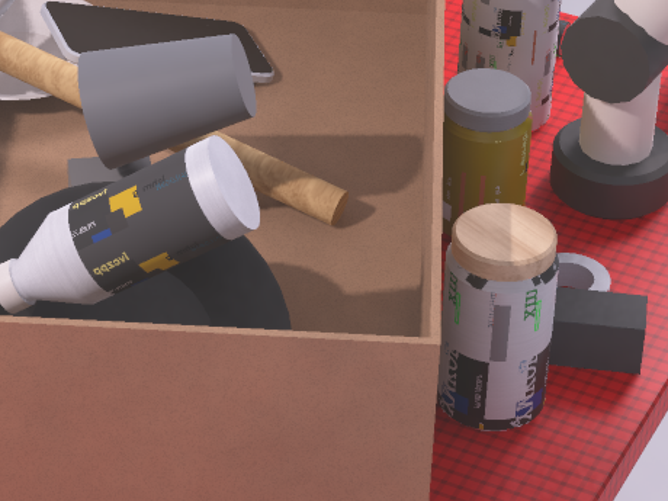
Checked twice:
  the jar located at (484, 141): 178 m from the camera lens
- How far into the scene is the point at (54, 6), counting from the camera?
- 195 cm, roughly.
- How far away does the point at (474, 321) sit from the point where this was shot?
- 164 cm or so.
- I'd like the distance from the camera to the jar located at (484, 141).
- About 178 cm, going by the photo. Is 178 m a typo?
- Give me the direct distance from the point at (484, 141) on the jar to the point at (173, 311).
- Estimated: 24 cm.
